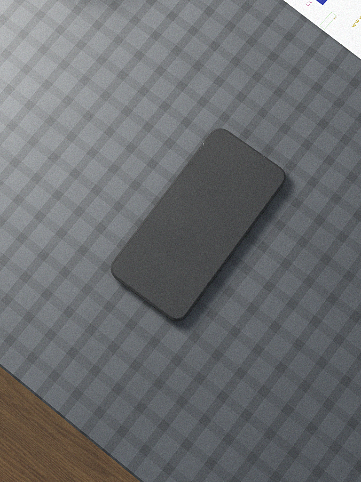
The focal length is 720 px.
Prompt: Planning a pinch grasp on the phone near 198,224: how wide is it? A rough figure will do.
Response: 0.07m

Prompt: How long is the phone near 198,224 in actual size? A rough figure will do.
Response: 0.14m

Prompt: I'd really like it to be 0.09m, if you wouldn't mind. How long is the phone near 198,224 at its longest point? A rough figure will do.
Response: 0.14m

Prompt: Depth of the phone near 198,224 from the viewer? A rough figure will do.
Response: 0.55m

